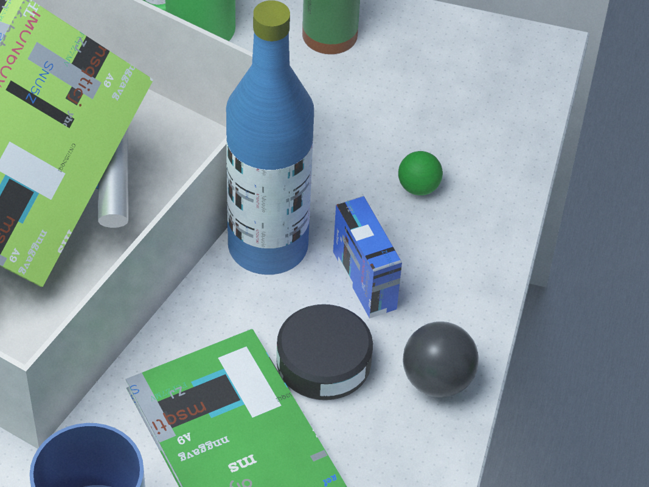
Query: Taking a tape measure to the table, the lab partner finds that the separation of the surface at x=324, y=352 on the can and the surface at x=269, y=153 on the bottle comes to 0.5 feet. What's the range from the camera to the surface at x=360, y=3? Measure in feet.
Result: Roughly 5.2 feet.
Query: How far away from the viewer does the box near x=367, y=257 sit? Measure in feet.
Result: Roughly 4.4 feet.
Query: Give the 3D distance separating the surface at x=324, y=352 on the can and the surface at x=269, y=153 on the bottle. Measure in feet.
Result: 0.5 feet.
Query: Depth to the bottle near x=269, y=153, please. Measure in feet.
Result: Roughly 4.2 feet.
